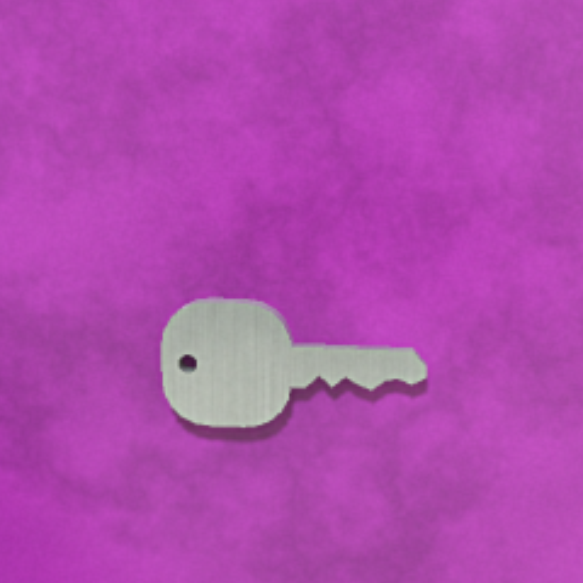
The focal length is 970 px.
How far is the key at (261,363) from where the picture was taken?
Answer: The depth is 20.4 centimeters.
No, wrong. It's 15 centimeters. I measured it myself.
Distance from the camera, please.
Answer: It's 15 centimeters away.
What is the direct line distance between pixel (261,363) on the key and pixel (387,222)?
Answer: 2.9 centimeters
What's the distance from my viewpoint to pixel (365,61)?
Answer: That's 14 centimeters.
